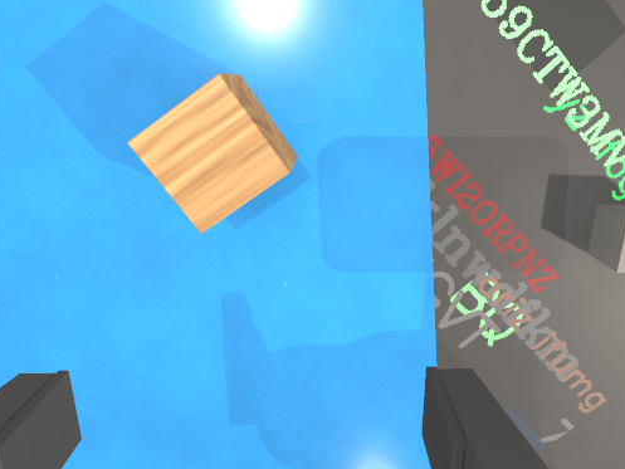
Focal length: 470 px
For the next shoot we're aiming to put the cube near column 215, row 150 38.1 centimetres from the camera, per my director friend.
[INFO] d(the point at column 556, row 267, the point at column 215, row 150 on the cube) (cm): 15
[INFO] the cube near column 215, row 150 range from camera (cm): 15.2
